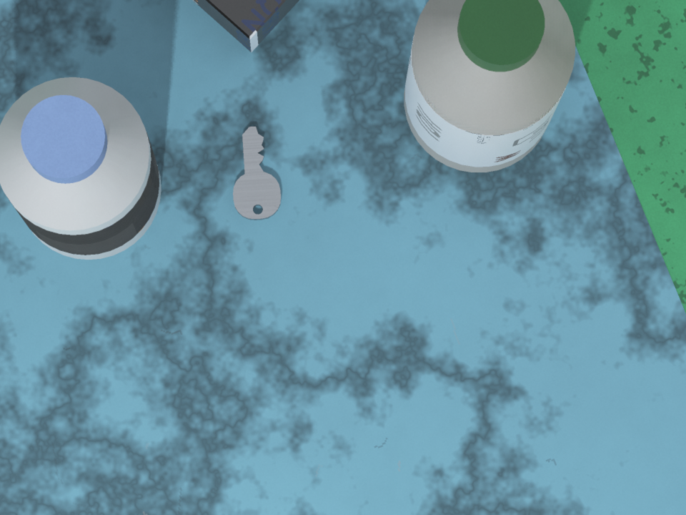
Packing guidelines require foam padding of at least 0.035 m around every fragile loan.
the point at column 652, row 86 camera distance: 1.16 m
